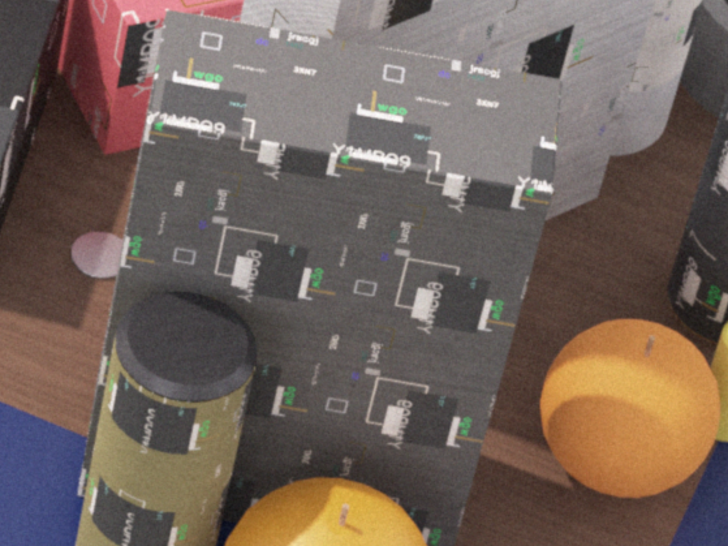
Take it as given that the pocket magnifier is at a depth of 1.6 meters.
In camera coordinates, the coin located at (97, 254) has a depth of 2.02 meters.
